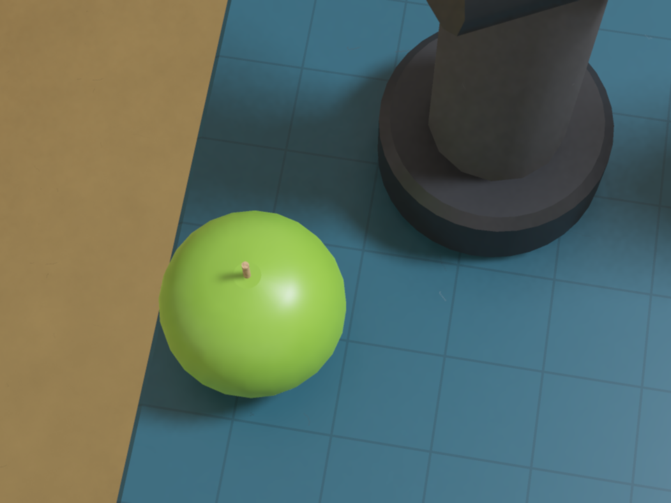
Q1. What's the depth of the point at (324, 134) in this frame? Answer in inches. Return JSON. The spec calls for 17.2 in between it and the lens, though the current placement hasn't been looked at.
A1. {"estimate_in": 23.2}

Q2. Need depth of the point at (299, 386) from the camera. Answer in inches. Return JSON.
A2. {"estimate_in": 21.8}

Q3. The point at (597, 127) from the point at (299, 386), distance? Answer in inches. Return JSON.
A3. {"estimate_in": 5.8}

